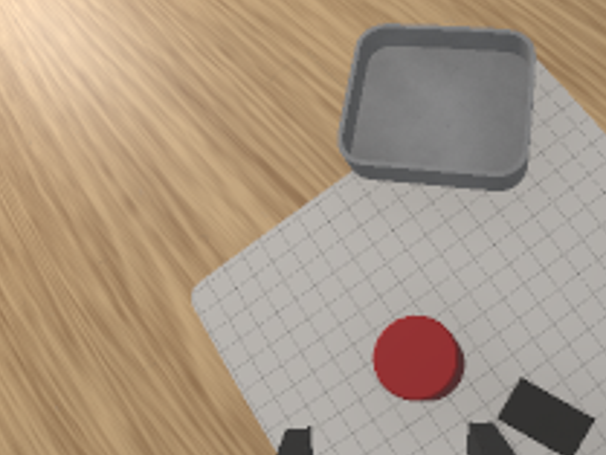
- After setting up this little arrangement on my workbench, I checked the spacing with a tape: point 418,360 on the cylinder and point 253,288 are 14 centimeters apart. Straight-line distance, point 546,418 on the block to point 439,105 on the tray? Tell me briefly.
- 21 centimeters
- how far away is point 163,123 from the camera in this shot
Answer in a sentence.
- The camera is 48 centimeters from point 163,123.
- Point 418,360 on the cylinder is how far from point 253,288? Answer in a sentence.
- The answer is 14 centimeters.
